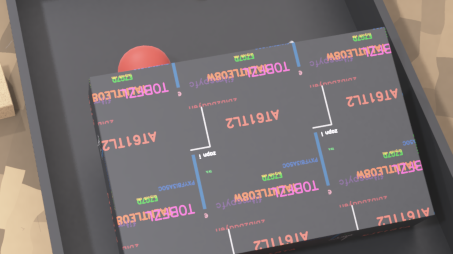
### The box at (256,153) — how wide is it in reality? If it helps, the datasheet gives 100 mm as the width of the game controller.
199 mm

